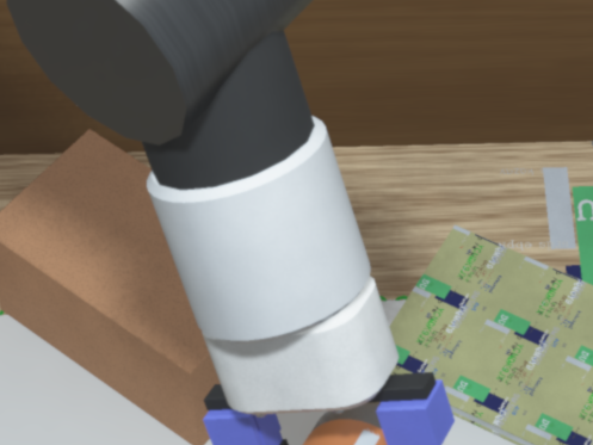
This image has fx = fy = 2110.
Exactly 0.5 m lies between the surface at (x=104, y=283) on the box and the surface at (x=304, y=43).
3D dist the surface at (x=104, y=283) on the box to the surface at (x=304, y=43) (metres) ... 0.5
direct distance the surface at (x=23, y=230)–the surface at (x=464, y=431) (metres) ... 0.3
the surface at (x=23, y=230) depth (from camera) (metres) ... 1.5
